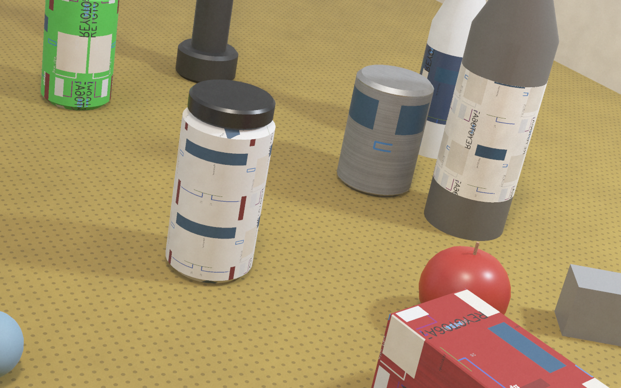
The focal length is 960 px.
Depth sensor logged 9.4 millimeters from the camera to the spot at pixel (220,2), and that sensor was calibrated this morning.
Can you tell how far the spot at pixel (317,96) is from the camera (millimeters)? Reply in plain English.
The camera is 1140 millimeters from the spot at pixel (317,96).
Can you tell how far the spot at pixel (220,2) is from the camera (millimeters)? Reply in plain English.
I think there's been a mix-up: it looks like 1083 millimeters, not 9.4 millimeters.
